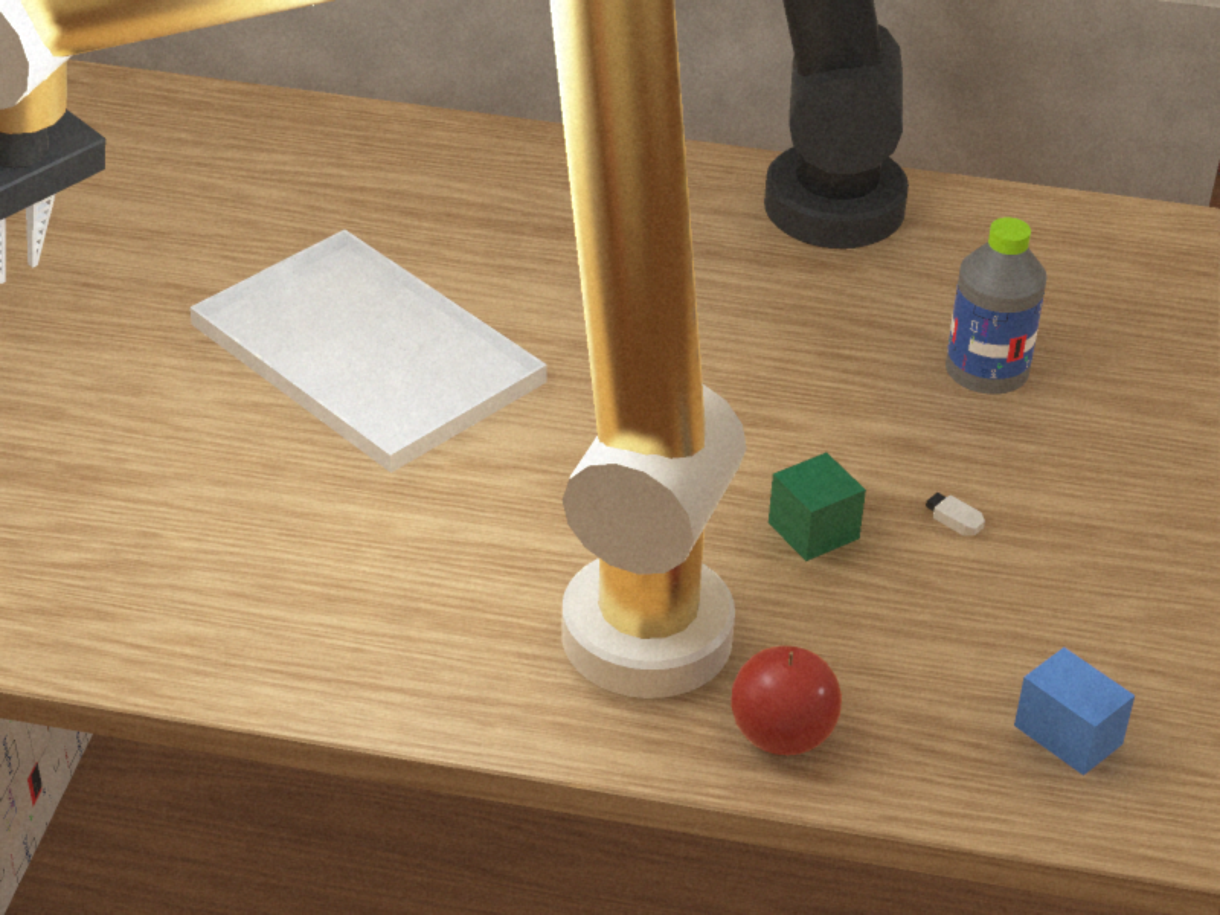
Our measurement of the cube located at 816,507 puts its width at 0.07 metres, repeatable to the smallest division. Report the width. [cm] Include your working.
Real size = 7.0 cm (from the question)
Answer: 7.0 cm
